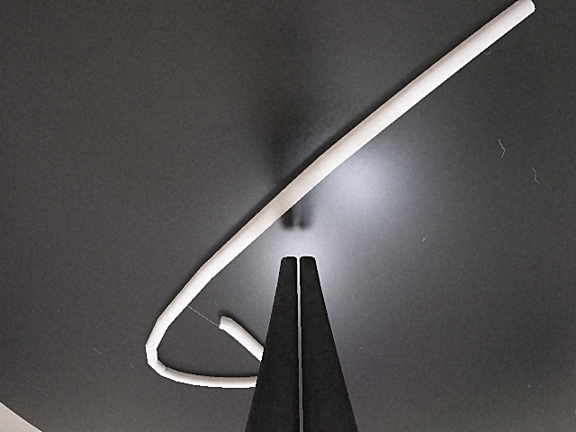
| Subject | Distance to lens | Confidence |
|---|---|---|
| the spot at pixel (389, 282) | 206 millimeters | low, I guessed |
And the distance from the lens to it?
133 millimeters

